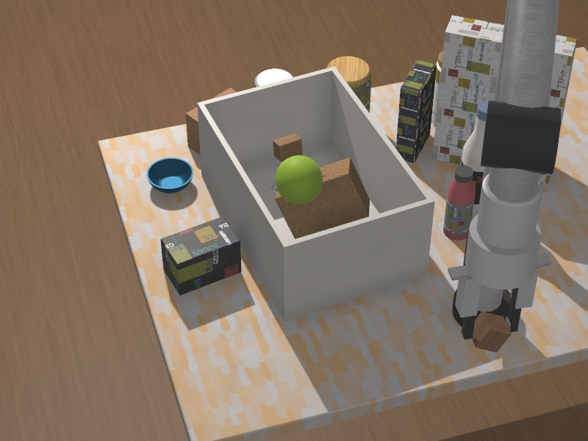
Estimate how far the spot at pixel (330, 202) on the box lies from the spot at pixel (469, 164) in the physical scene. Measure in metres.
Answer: 0.24
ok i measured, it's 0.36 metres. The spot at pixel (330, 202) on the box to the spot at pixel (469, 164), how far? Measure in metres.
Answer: 0.36
